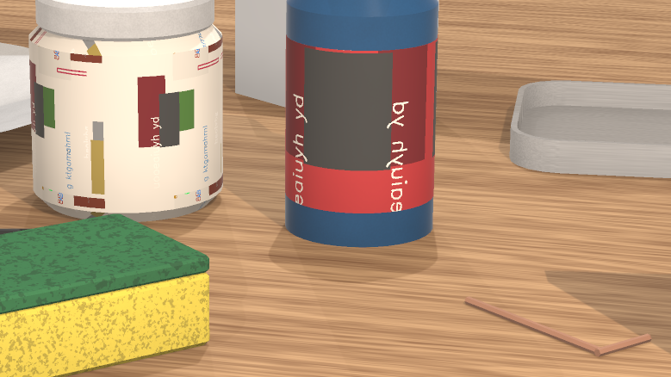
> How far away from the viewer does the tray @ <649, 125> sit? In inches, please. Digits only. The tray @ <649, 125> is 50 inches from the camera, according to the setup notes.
50
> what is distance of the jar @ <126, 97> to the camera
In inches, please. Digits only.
42
